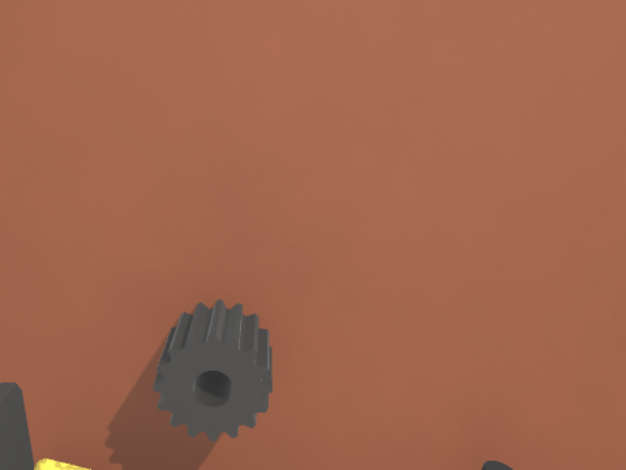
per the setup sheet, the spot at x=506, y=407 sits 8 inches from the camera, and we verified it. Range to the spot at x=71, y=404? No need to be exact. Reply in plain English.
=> That's 8 inches.
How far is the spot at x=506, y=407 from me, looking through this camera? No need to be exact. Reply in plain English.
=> Depth: 8 inches.
